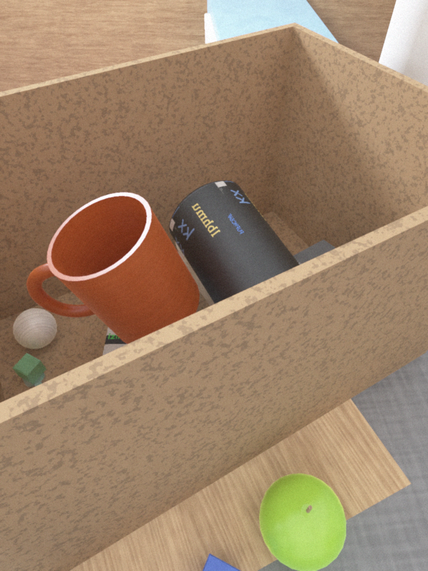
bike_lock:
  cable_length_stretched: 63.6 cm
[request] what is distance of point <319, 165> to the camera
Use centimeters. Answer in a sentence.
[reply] The depth is 42.3 cm.
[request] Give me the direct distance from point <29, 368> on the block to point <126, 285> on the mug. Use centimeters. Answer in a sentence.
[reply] It's about 18.7 cm.
